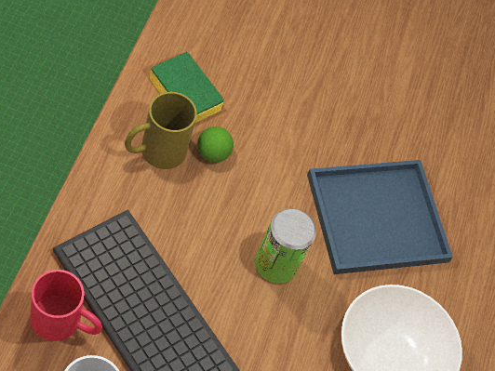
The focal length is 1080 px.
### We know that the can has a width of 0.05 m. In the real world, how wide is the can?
0.05 m

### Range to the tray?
1.31 m

